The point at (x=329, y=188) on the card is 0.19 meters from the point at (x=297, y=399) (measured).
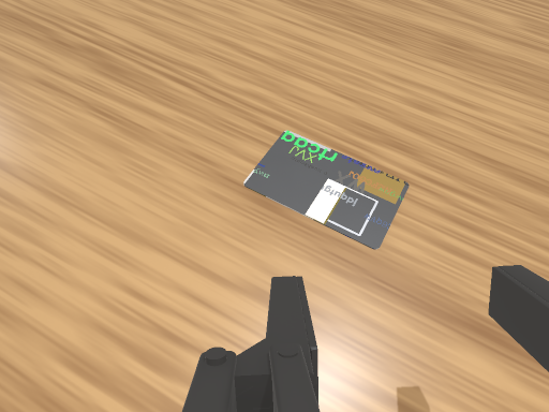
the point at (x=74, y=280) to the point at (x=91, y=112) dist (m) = 0.126
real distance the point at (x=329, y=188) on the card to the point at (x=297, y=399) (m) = 0.19
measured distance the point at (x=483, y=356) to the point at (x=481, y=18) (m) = 0.311
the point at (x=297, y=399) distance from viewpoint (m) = 0.076
